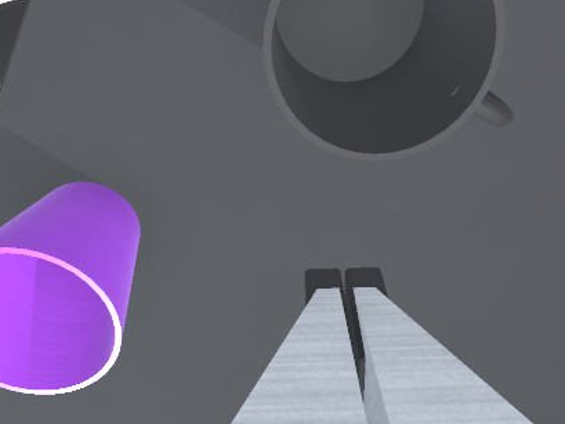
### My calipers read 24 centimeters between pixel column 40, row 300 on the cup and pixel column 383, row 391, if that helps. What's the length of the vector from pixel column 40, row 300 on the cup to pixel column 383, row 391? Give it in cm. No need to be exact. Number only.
24

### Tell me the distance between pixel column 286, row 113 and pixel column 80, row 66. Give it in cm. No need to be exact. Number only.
13

